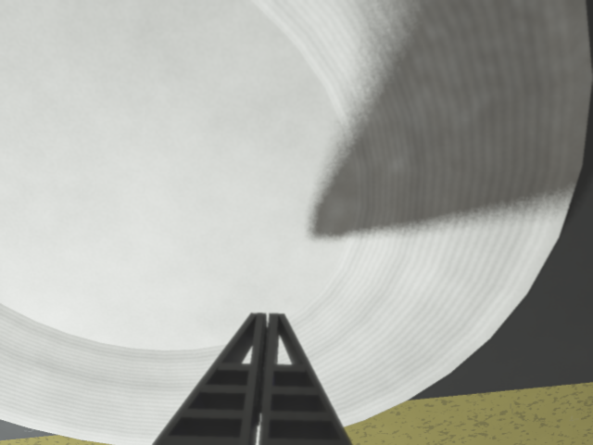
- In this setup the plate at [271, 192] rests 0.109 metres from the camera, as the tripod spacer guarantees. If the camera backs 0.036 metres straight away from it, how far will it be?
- That comes to 0.145 metres.
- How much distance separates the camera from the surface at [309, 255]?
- In camera coordinates, the surface at [309, 255] has a depth of 0.121 metres.
